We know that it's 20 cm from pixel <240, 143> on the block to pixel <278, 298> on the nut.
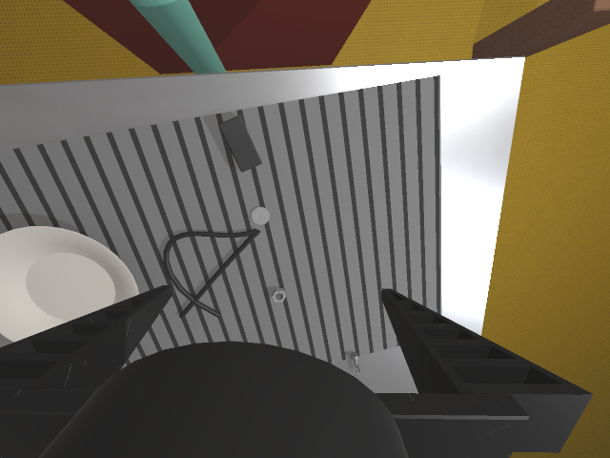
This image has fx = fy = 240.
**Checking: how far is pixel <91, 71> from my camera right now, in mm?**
994mm

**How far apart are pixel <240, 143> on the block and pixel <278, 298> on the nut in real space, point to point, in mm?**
200mm

